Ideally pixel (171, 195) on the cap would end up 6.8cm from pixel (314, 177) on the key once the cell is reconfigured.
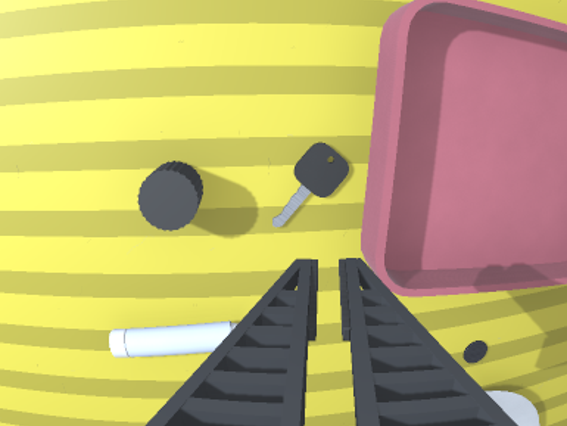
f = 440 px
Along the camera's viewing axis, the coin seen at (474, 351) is 29.7cm out.
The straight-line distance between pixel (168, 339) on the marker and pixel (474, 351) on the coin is 21.8cm.
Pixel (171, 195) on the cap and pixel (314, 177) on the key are 8.2cm apart.
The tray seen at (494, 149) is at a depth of 25.5cm.
